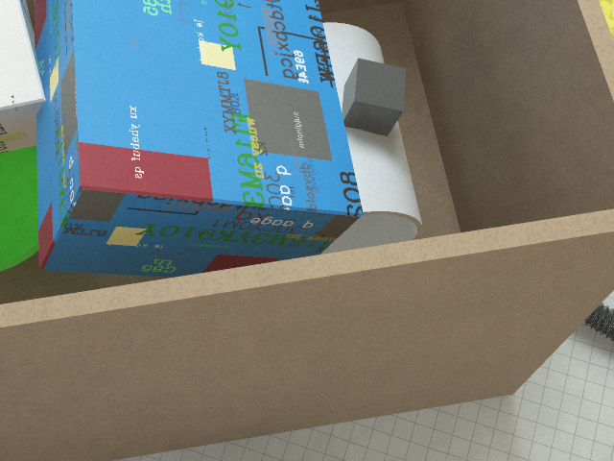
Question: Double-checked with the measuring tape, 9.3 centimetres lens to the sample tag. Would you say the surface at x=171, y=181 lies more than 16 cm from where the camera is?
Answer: Yes

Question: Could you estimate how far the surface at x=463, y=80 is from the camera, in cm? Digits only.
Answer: 40.6

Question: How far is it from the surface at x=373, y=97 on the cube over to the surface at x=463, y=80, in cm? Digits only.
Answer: 5

